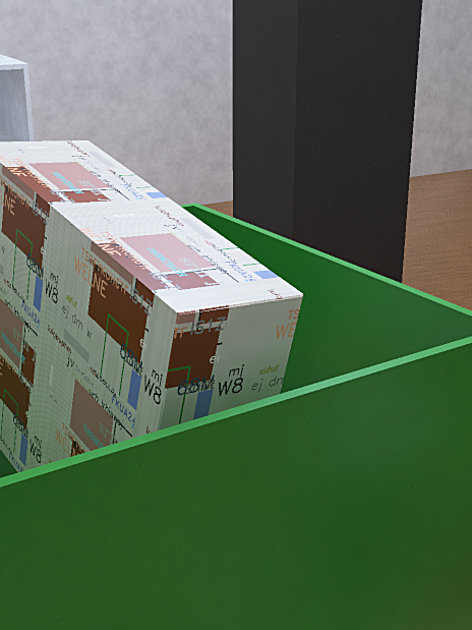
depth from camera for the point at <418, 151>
5.073m
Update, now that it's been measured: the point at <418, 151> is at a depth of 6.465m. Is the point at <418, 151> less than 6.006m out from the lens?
no
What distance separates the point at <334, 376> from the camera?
0.764m
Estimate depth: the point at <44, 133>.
5.177m
